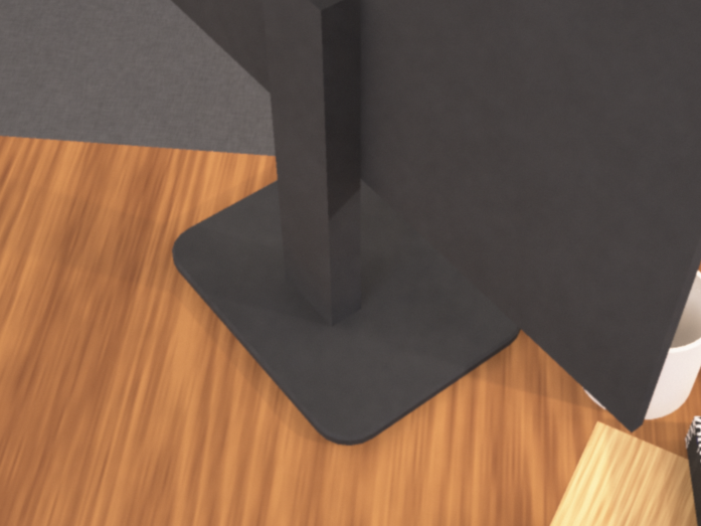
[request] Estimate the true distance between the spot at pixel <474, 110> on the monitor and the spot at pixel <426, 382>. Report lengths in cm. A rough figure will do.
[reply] 25cm
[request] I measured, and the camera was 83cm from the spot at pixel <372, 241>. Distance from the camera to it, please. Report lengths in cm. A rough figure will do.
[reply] 83cm
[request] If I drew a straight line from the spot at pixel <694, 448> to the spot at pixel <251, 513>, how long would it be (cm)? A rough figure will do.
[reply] 28cm
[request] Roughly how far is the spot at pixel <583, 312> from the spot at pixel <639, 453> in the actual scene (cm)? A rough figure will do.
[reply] 21cm
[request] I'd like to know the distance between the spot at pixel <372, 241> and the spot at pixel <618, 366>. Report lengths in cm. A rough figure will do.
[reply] 30cm
